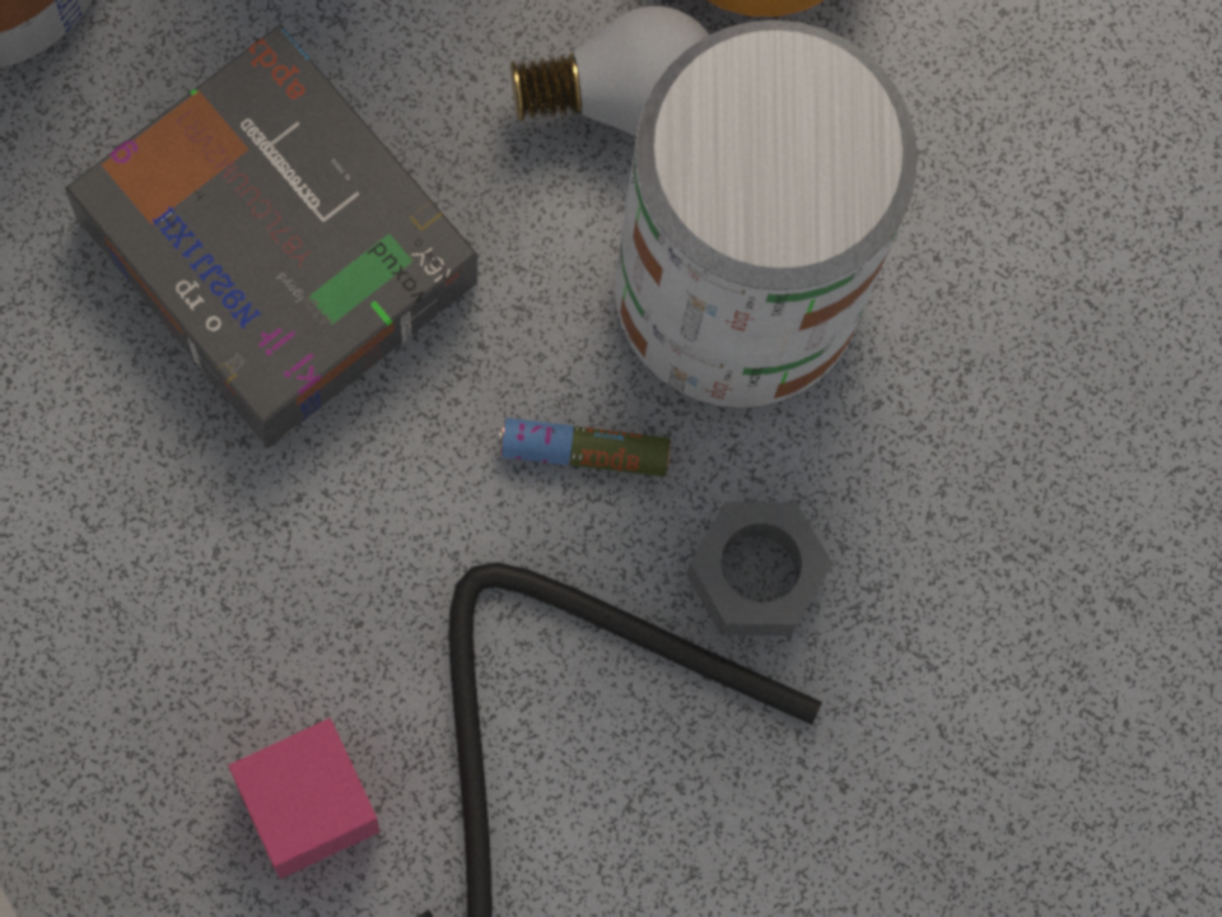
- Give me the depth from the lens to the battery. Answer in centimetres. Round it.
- Approximately 88 cm
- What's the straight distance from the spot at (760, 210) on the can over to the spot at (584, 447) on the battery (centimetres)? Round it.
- Approximately 12 cm
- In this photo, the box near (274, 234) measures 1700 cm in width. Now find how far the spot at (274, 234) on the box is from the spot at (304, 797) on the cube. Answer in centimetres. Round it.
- Approximately 15 cm
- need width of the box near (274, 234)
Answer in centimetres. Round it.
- 1700 cm can't be right. It looks like about 7 cm.
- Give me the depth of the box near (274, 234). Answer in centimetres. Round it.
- Approximately 87 cm
